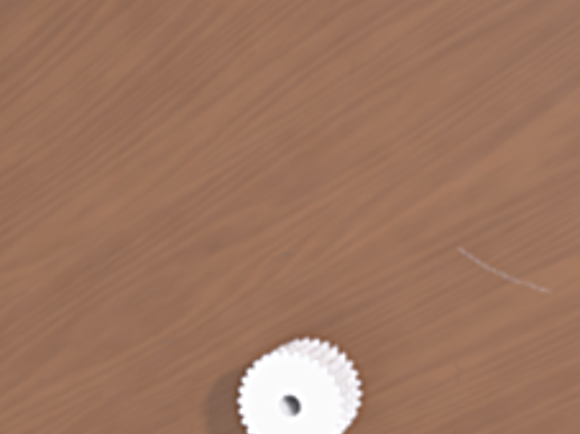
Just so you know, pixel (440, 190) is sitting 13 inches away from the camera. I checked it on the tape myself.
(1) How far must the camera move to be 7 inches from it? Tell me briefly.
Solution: That comes to 6 inches.
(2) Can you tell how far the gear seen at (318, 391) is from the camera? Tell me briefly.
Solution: Relative to the camera, the gear seen at (318, 391) sits at a depth of 12.6 inches.
